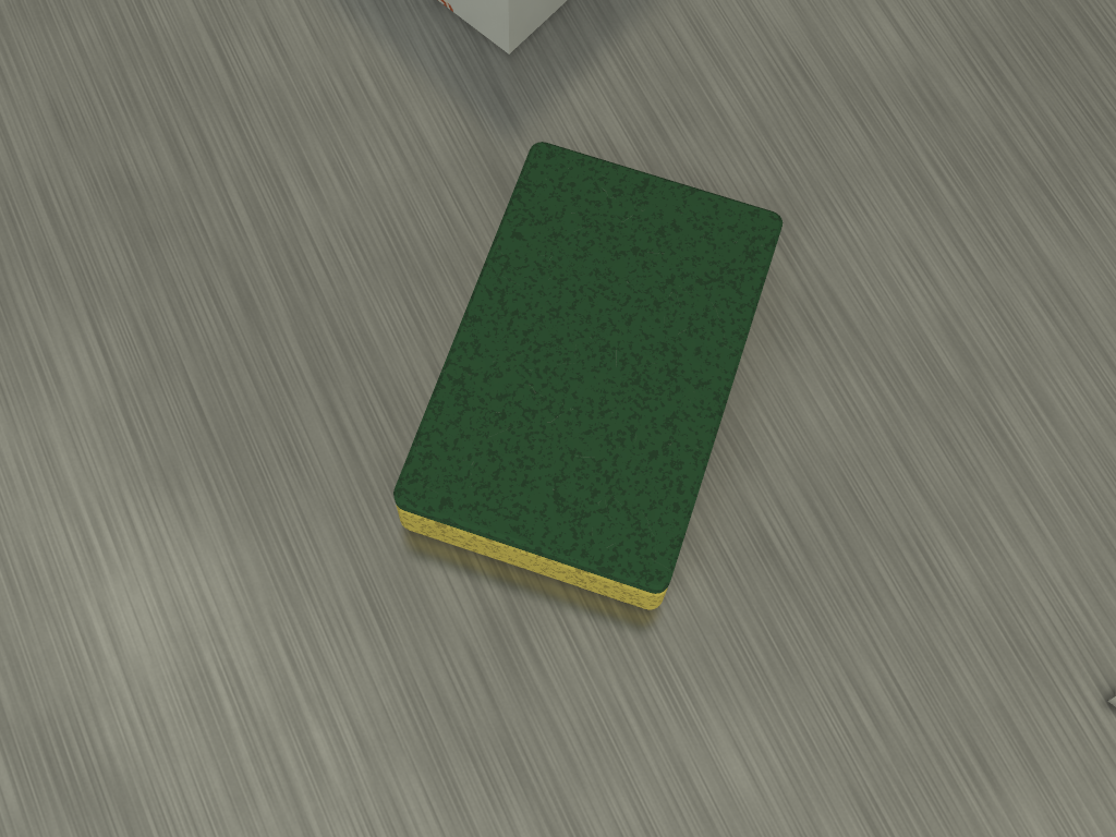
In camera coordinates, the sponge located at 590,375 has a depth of 15 in.
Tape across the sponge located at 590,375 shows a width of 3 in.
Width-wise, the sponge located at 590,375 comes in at 3 in.
